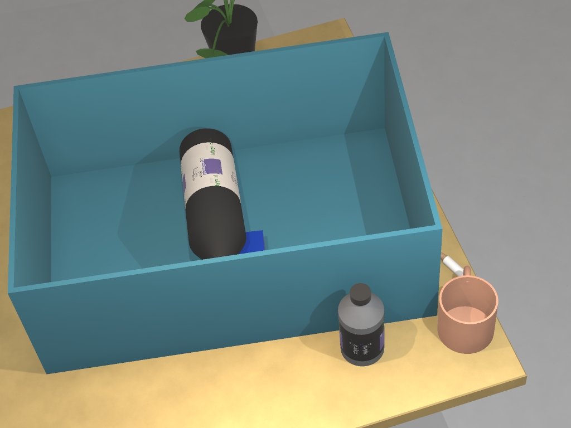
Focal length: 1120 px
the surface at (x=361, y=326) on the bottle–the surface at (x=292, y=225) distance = 0.3 m
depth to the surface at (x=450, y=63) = 3.1 m
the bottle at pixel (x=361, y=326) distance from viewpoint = 1.6 m
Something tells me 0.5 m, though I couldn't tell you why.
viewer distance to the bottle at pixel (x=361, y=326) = 1.6 m
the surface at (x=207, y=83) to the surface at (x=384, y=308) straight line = 0.5 m
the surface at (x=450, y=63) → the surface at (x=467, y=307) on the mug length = 1.5 m
